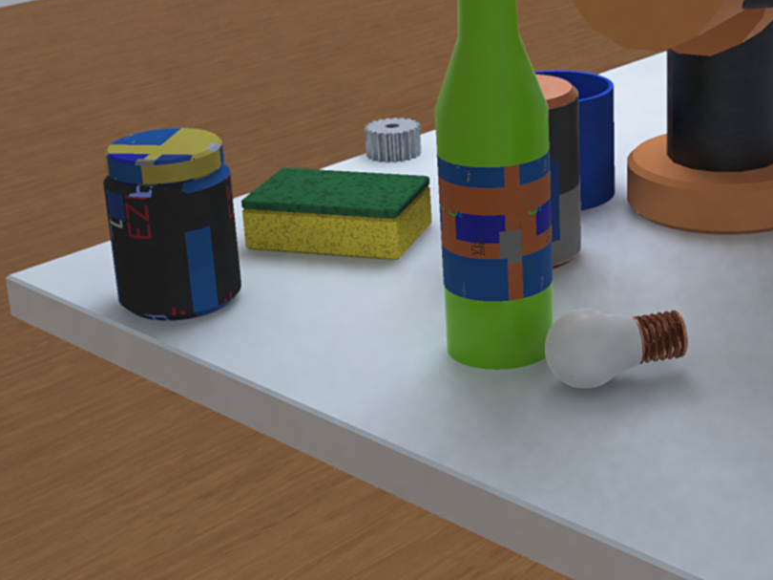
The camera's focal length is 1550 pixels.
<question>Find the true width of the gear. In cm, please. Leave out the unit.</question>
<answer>4.2</answer>
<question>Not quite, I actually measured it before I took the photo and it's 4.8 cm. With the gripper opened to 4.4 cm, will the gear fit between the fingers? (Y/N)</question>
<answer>N.</answer>
